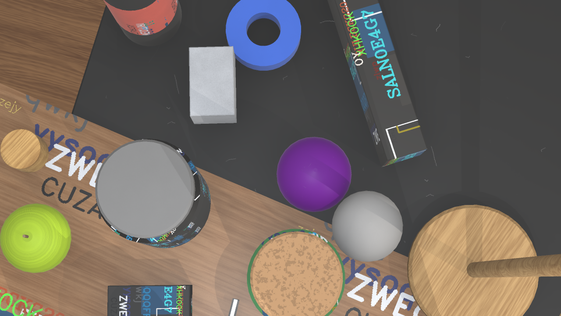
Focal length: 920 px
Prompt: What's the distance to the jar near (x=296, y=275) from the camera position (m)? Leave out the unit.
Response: 0.715

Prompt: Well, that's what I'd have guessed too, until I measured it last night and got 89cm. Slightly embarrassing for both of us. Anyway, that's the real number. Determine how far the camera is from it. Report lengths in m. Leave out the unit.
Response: 0.89

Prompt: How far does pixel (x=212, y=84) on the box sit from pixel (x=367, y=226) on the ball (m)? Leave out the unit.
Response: 0.232

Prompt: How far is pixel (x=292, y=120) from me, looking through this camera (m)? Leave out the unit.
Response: 1.066

